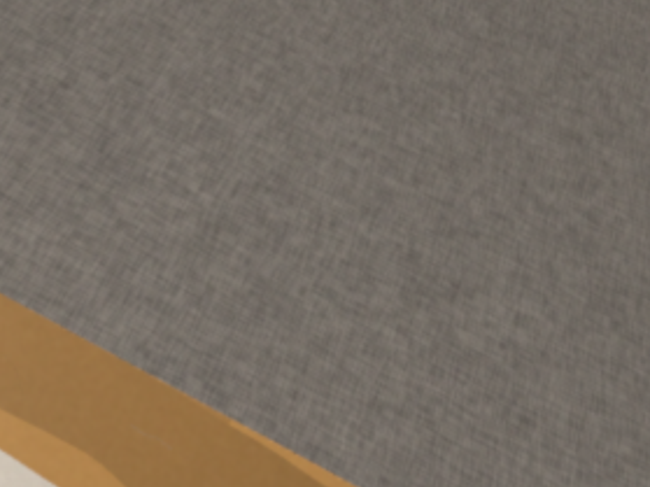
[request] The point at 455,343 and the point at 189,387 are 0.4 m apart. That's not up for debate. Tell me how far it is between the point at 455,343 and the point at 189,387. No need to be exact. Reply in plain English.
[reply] The straight-line distance between the point at 455,343 and the point at 189,387 is 0.4 m.
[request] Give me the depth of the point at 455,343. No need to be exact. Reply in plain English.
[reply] The distance between the lens and the point at 455,343 is 1.6 m.
